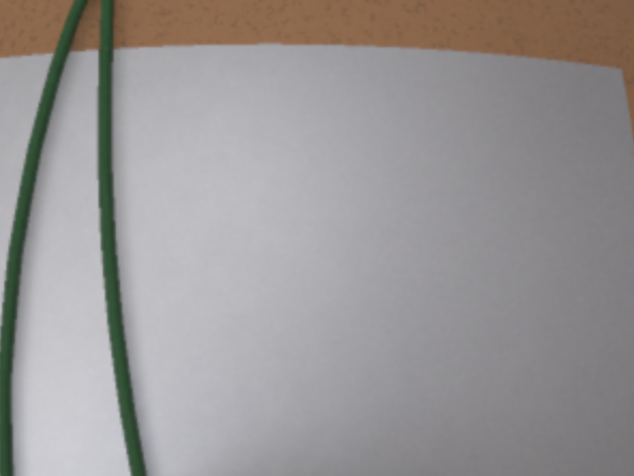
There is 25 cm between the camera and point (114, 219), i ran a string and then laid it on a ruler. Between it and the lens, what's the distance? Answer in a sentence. It's 25 cm.
